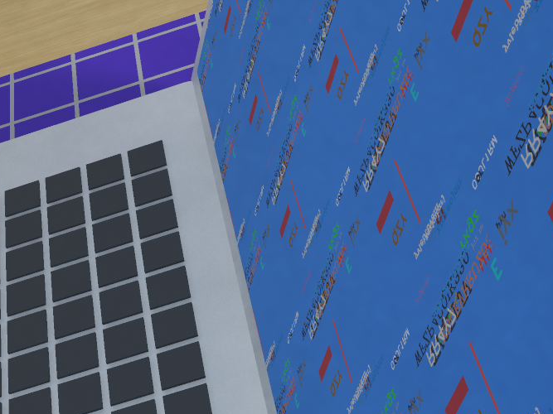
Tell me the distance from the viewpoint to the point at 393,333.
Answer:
0.279 meters or so.
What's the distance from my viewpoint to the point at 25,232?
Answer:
Its depth is about 0.468 meters.
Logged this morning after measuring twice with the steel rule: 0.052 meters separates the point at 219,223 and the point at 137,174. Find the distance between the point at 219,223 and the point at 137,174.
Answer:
Using the given value, 0.052 meters.
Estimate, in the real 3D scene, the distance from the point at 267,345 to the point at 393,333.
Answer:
It comes to 0.106 meters.
